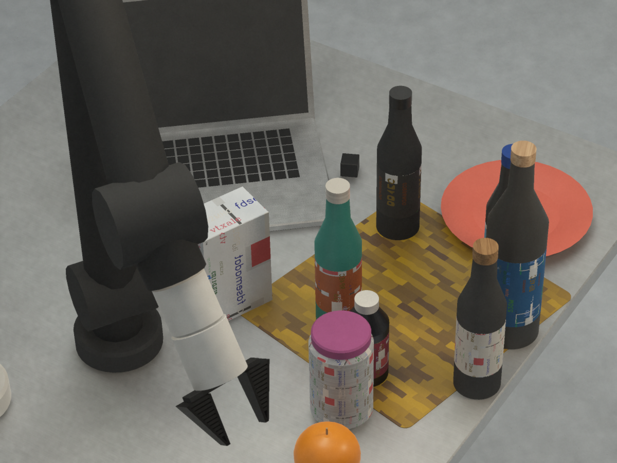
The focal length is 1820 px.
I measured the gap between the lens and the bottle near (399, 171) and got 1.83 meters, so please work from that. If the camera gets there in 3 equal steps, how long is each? 0.61 meters
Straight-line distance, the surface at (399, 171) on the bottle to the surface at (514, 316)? 0.2 meters
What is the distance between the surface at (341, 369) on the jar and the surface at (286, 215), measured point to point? 0.31 meters
